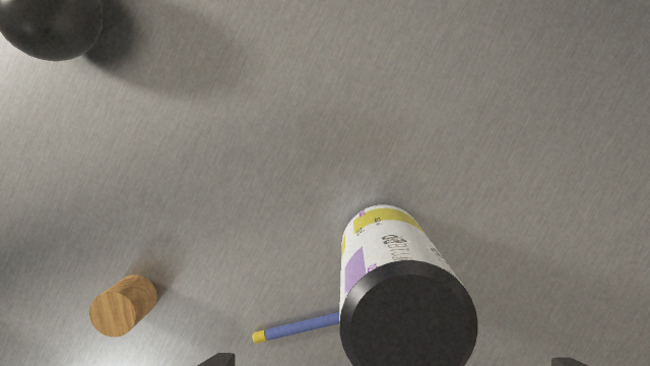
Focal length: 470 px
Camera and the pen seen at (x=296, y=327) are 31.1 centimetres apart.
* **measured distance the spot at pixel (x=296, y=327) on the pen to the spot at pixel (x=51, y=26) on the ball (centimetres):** 22.9
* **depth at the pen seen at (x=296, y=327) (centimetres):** 31.1
